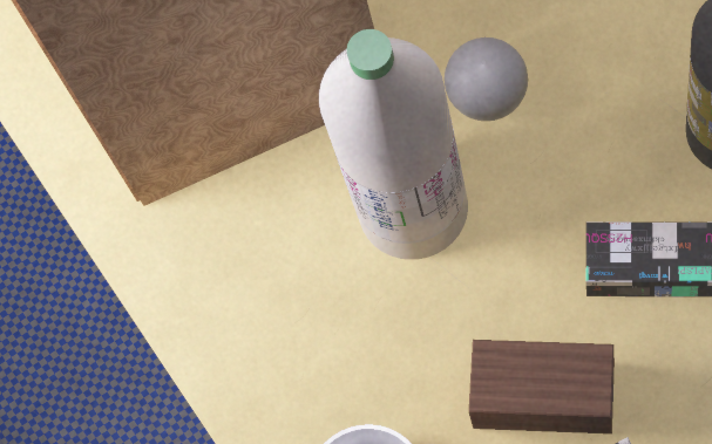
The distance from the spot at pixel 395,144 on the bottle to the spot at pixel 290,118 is 0.25 metres.
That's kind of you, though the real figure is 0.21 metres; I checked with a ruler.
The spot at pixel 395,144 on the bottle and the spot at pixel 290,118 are 0.21 metres apart.
